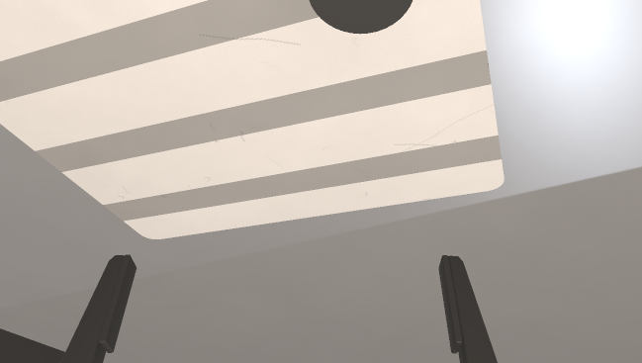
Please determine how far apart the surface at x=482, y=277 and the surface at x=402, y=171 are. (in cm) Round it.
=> It's about 14 centimetres.
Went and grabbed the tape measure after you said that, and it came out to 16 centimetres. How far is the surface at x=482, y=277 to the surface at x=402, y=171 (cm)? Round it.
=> Straight line: 16 centimetres.
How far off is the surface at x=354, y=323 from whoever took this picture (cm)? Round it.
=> The camera is 52 centimetres from the surface at x=354, y=323.
